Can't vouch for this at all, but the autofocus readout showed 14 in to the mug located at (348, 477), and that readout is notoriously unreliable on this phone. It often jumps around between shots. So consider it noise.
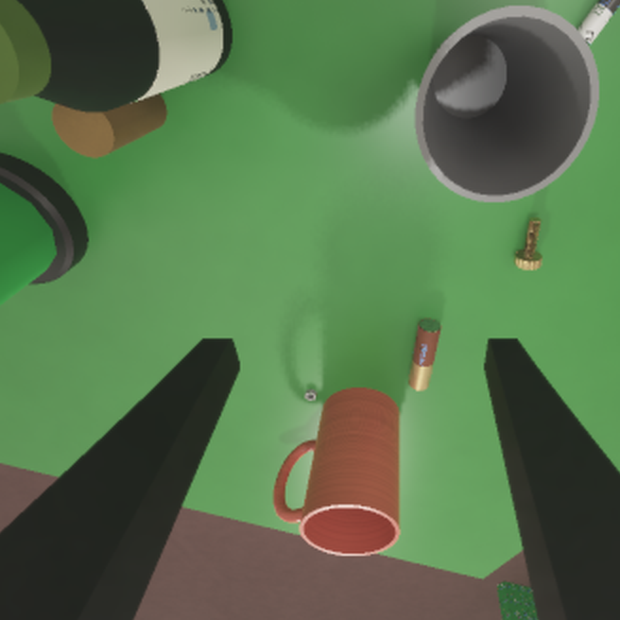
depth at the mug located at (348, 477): 13 in
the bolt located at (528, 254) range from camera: 11 in
